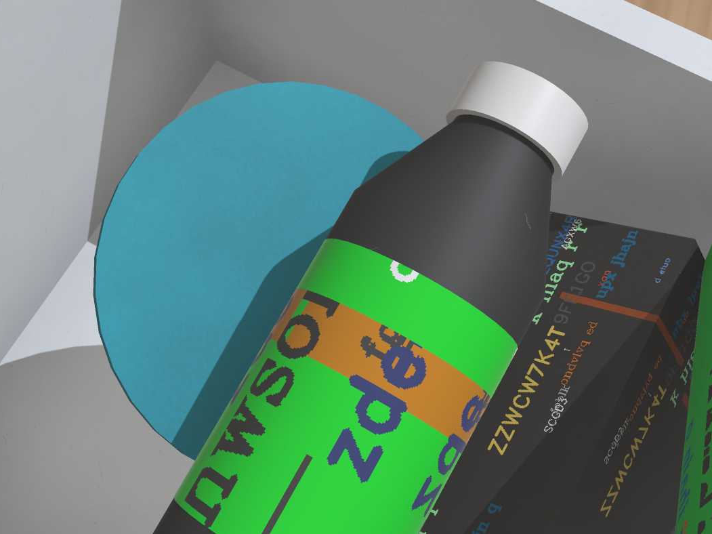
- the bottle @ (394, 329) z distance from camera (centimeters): 20.1
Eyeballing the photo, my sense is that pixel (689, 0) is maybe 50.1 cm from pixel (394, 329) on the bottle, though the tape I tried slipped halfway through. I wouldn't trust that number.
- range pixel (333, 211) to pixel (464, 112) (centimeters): 4.4
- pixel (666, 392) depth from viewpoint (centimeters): 25.7
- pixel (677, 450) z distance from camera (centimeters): 26.9
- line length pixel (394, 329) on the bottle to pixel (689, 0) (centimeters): 25.1
